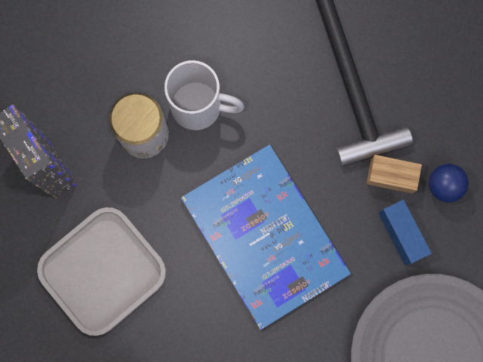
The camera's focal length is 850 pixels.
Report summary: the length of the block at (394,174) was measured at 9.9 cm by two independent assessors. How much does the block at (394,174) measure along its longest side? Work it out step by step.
Physical size ~ 9.9 cm (your figure)
There's nothing to calculate: the length is 9.9 cm.
